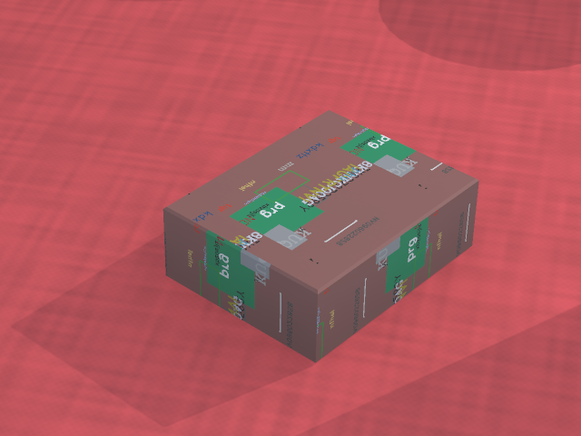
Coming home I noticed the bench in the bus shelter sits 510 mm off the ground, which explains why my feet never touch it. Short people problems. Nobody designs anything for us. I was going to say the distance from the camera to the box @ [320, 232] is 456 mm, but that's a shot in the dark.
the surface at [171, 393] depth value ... 446 mm.
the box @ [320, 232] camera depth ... 466 mm.
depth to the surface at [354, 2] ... 648 mm.
